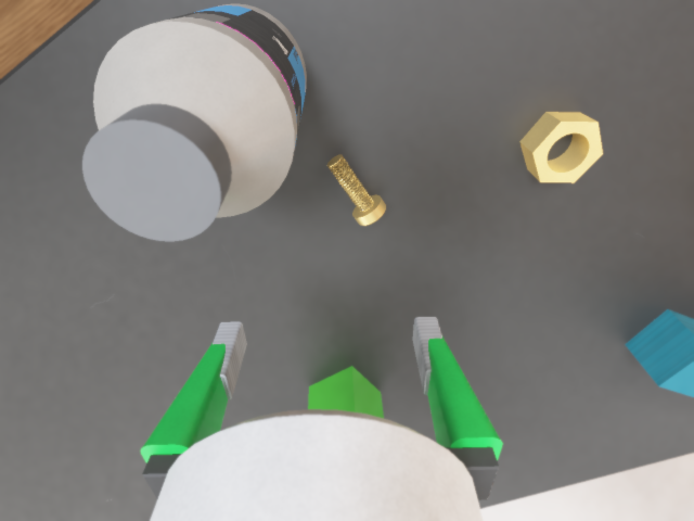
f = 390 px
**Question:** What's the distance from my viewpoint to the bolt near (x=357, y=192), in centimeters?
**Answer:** The bolt near (x=357, y=192) sits 21.3 centimetres from the camera.

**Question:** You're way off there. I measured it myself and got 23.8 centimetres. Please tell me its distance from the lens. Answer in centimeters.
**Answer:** The scene depth at the bolt near (x=357, y=192) is 23.8 centimetres.

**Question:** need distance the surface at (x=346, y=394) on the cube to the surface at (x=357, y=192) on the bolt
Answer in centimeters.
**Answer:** The straight-line distance between the surface at (x=346, y=394) on the cube and the surface at (x=357, y=192) on the bolt is 18.5 centimetres.

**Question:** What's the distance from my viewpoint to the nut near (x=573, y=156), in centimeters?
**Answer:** The nut near (x=573, y=156) is at a depth of 23.6 centimetres.

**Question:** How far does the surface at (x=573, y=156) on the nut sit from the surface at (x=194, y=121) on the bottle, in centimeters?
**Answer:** Between the surface at (x=194, y=121) on the bottle and the surface at (x=573, y=156) on the nut, the distance is 22.3 centimetres.

